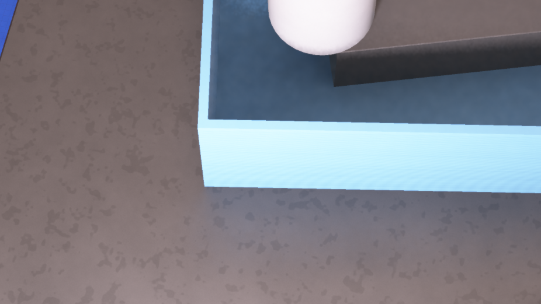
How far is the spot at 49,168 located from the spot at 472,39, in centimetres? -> ~36.4 centimetres
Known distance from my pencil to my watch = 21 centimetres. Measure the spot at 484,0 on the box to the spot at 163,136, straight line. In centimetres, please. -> ~29 centimetres
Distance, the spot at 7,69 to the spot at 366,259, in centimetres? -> ~34.8 centimetres
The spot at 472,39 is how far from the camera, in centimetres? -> ~111.2 centimetres
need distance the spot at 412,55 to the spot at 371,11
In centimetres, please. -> ~6.1 centimetres
